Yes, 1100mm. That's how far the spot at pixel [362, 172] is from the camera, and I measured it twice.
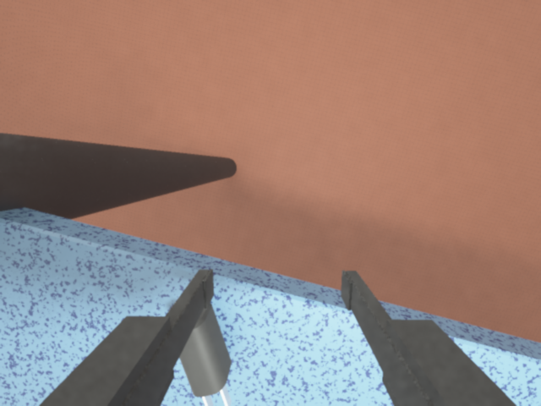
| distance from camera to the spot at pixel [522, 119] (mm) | 1035 |
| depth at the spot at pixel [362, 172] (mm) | 1100 |
